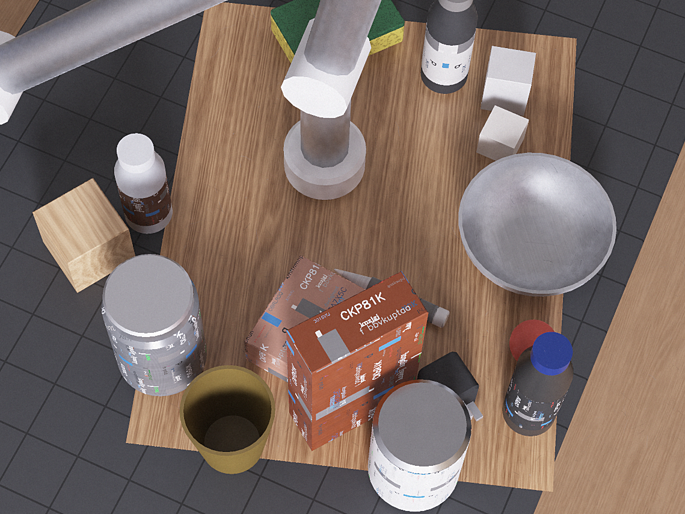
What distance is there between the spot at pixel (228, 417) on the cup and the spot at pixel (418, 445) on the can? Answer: 19.1 cm
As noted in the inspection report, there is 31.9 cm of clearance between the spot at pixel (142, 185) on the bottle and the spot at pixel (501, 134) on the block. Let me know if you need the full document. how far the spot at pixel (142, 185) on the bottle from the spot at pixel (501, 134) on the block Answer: 31.9 cm
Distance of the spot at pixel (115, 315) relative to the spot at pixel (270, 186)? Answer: 24.7 cm
